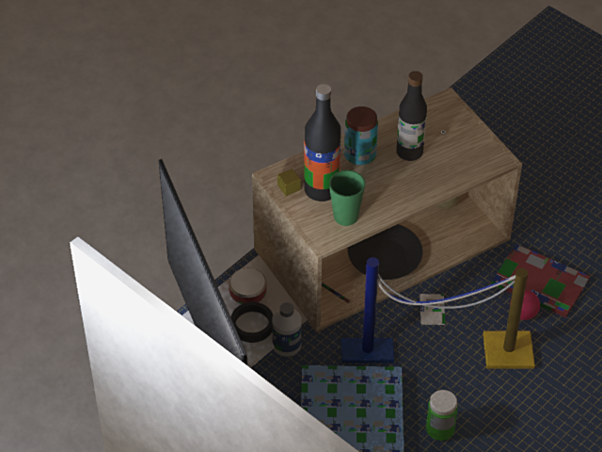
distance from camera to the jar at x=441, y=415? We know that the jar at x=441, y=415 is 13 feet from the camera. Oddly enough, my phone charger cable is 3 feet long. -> The stated value is 13 feet.
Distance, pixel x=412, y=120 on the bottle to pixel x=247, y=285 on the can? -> I get 2 feet.
